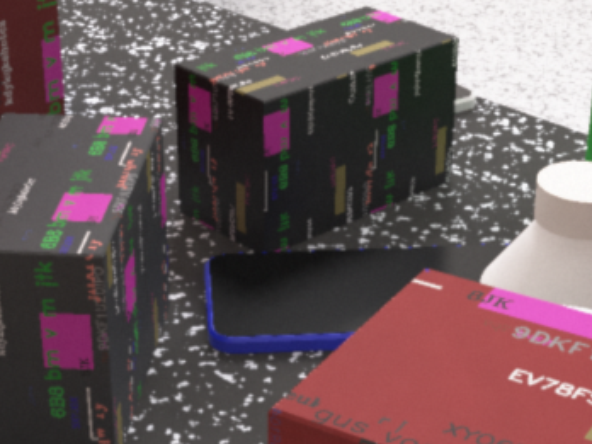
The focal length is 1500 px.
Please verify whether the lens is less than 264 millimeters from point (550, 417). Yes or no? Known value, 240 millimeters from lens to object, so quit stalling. yes
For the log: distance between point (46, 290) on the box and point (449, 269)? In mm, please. 180 millimeters
